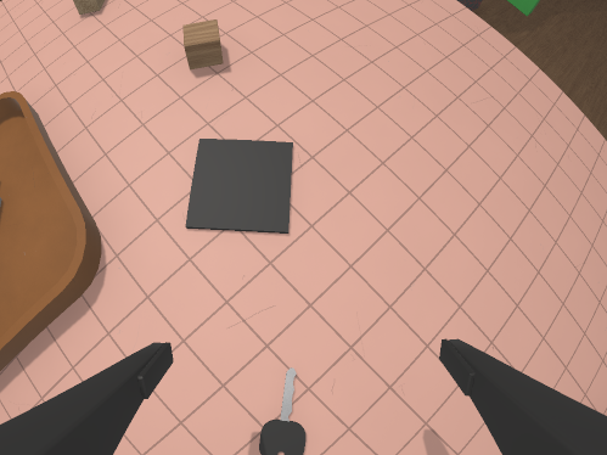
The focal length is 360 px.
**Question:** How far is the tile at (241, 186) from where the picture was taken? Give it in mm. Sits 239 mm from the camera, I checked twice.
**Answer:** 239 mm

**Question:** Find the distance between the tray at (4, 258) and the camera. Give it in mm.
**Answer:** approx. 206 mm

